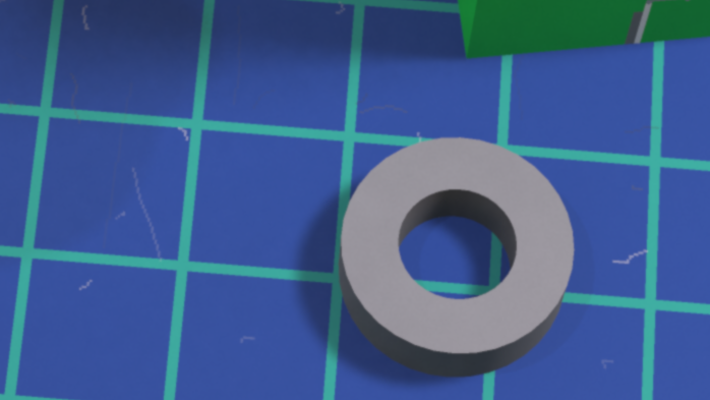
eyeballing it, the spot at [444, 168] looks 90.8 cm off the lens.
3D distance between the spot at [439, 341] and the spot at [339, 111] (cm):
8.2
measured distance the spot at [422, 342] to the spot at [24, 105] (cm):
13.5
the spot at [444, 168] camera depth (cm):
77.7
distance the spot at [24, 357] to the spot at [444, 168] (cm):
12.5
